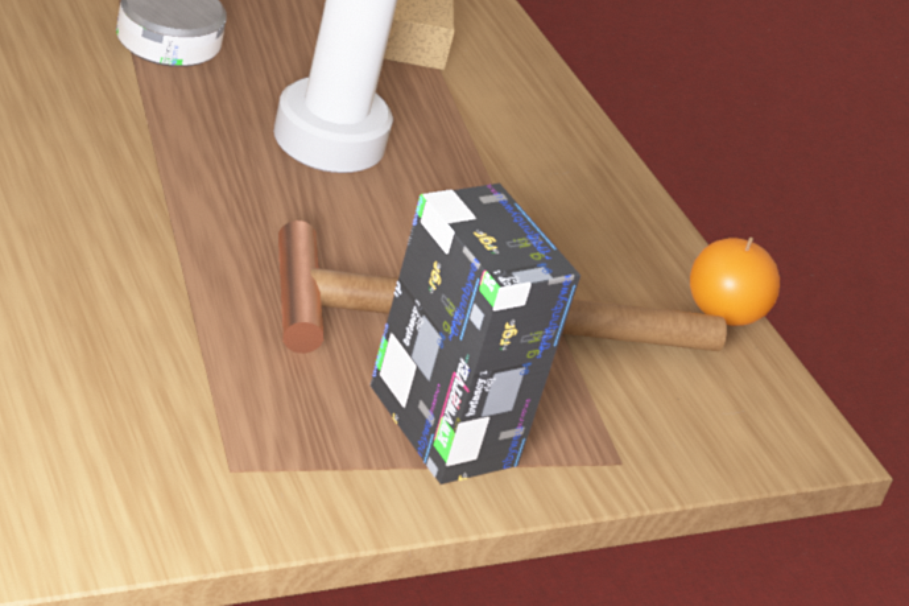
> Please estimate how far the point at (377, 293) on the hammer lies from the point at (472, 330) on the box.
About 17.6 cm
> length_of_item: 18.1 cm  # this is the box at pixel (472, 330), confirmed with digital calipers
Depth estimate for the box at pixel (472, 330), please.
About 114.4 cm
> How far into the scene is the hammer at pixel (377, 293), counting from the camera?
About 131.1 cm
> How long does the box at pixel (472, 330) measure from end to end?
18.1 cm
